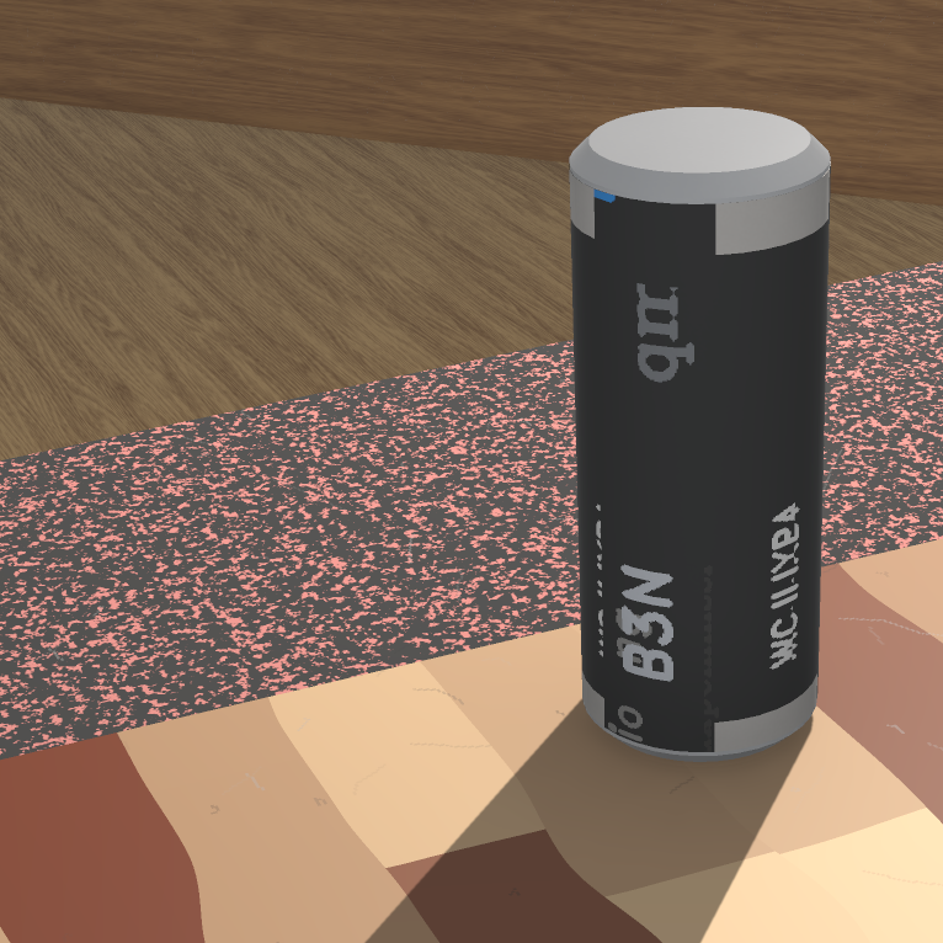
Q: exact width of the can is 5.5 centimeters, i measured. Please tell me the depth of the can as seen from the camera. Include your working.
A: True size ≈ 5.5 cm, as given
Opposite edges: (576, 434), (824, 434)
Apparent size = 824 − 576 = 248 px
Focal length ≈ 2370 px
Distance = focal length × true size / apparent size = 2370 × 5.5 / 248 = 52.6 cm
